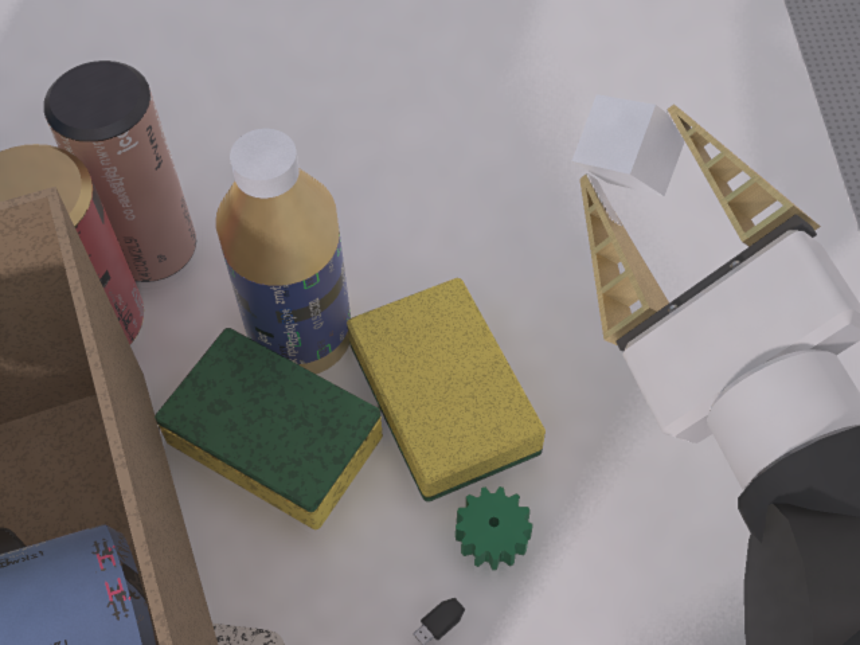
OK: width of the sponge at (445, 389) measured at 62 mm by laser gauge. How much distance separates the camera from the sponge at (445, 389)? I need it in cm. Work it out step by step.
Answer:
True span ~ 6.2 cm (from the question)
Opposite edges: (383, 415), (504, 358)
Span in the image = sqrt((504 - 383)**2 + (415 - 358)**2) = 134 px
Focal length ~ 1150 px
Depth = focal length * true span / span in the image = 1150 * 6.2 / 134 = 53.2 cm
